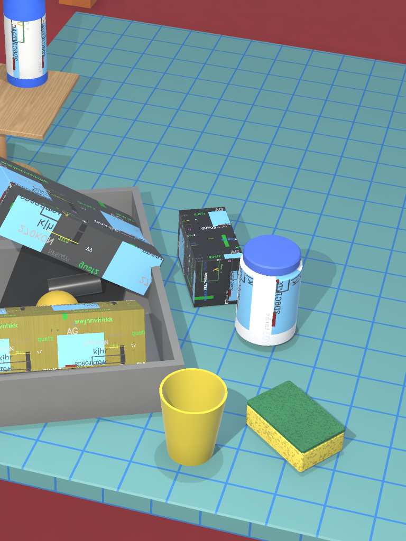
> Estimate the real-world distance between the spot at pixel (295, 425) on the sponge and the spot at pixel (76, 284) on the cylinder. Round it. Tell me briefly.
About 37 centimetres apart.
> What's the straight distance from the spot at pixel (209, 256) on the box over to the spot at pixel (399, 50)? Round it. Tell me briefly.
About 218 centimetres, straight-line.
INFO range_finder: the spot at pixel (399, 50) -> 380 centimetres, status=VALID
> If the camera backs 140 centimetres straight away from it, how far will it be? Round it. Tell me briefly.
It works out to 520 centimetres.
